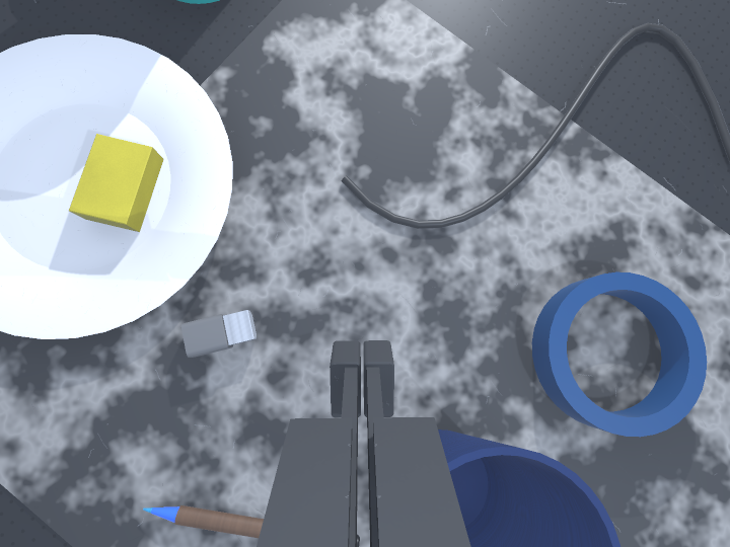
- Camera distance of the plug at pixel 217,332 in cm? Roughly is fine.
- Roughly 27 centimetres.
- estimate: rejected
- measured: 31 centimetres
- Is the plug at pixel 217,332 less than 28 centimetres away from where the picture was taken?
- No.
